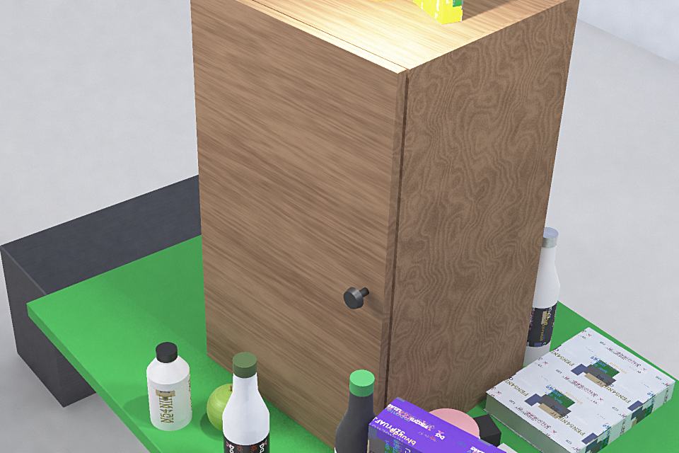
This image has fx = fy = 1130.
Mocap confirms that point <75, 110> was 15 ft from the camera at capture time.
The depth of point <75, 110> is 15 ft.
